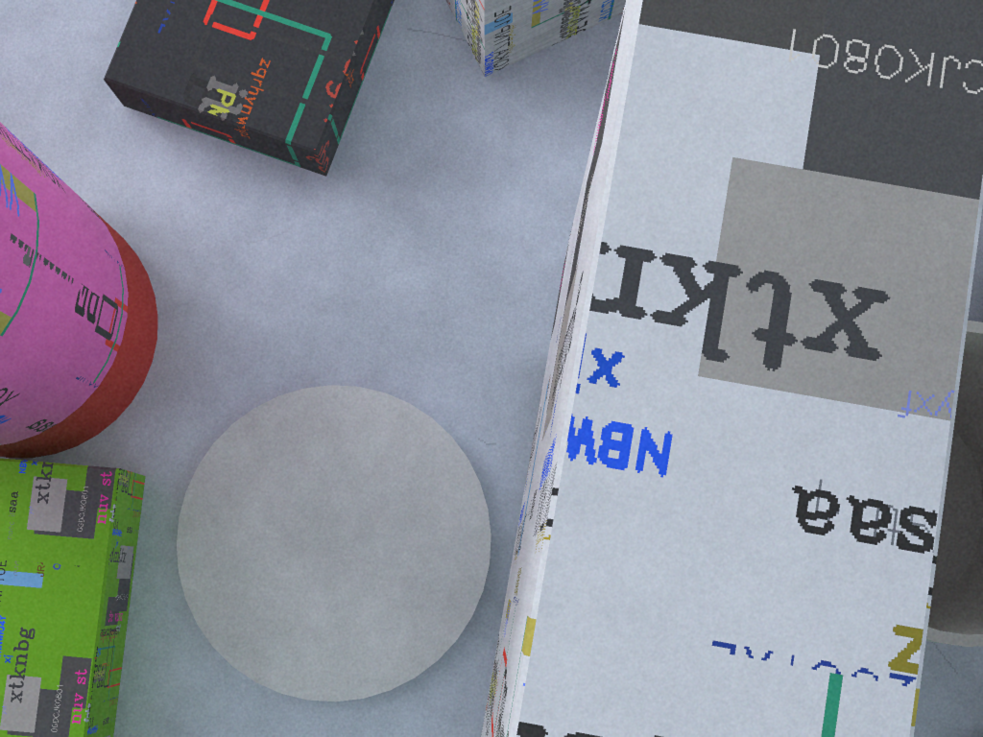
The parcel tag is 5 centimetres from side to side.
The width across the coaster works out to 10 centimetres.
